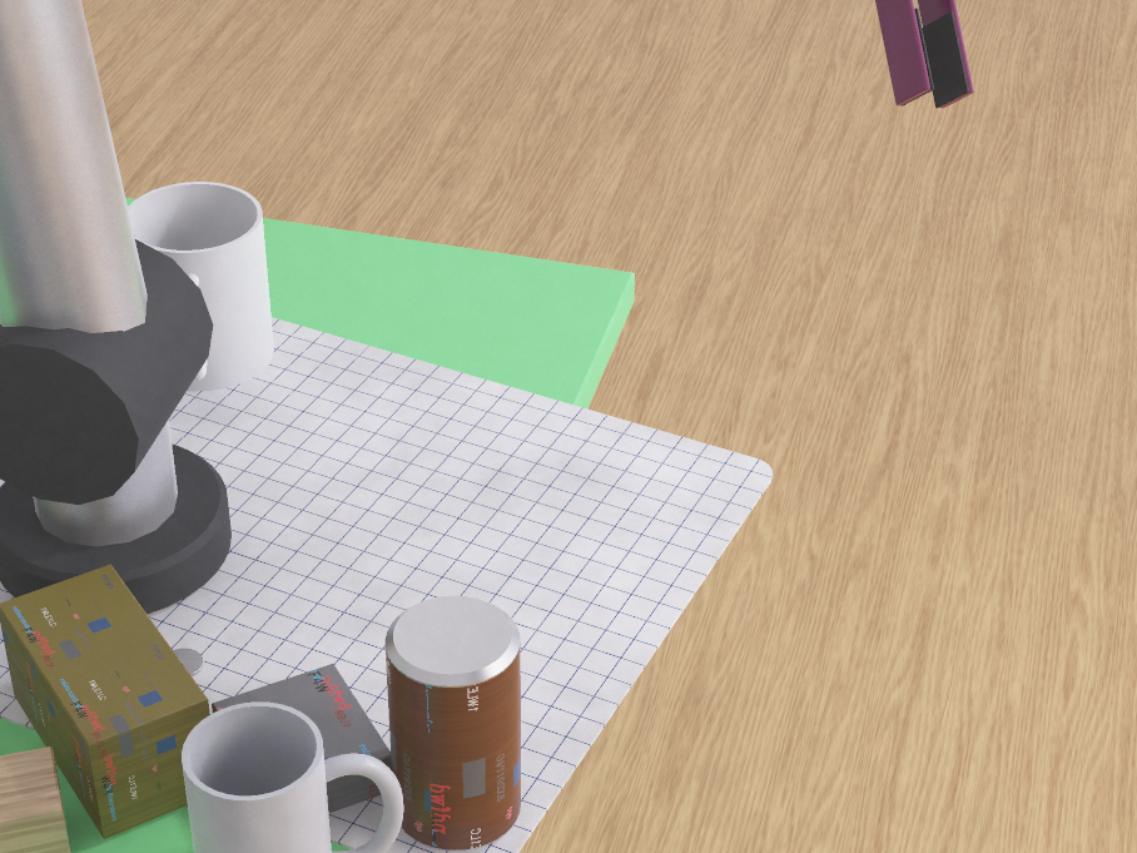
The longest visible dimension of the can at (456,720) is 5.2 inches.
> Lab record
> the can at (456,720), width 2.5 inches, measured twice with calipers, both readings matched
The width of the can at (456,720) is 2.5 inches.
